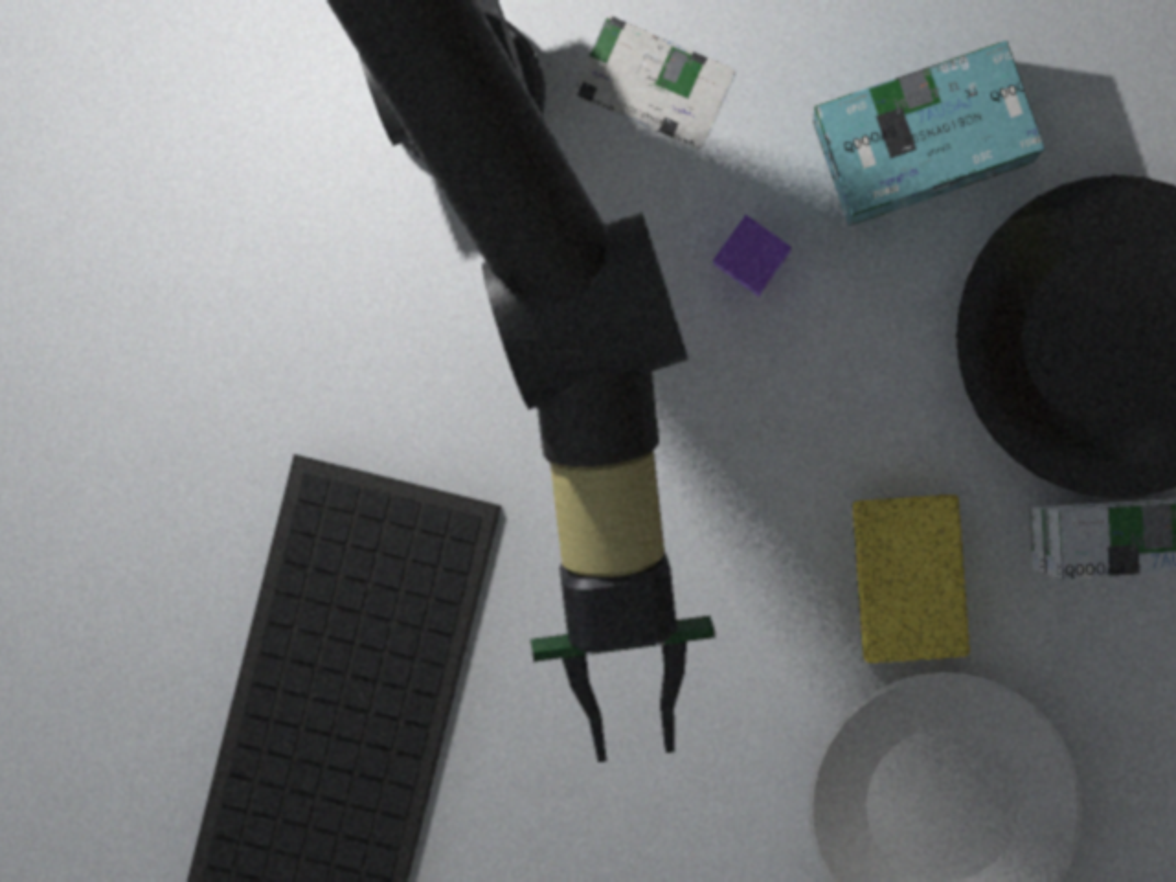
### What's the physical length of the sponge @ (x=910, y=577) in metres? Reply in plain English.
0.1 m.

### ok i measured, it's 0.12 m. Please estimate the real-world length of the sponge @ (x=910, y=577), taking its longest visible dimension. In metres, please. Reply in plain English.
It's 0.12 m long.

